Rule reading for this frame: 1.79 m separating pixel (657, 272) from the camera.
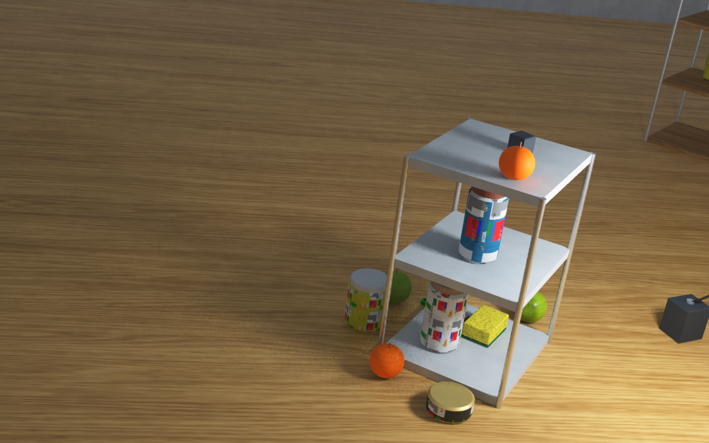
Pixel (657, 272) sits 1.79 m from the camera.
